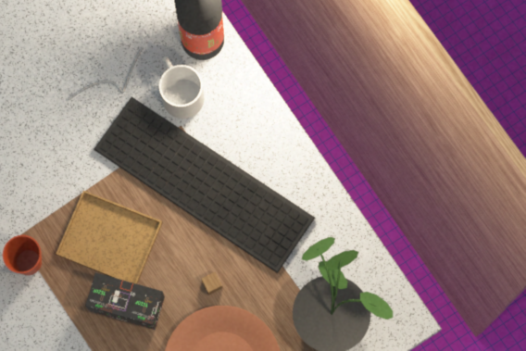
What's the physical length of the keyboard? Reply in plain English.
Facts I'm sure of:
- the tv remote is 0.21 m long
Roughly 0.43 m at its longest.

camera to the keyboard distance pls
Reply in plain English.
Around 2.96 m.

